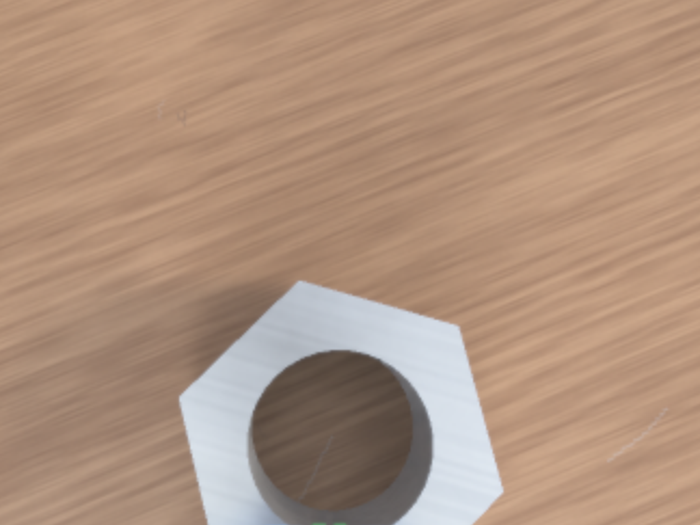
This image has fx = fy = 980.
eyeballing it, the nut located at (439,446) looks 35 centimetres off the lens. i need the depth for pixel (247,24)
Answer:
~15.5 centimetres
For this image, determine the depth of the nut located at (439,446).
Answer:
~13.3 centimetres
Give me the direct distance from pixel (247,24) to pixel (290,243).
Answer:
~3.6 centimetres
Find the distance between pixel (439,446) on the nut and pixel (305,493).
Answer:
~2.8 centimetres
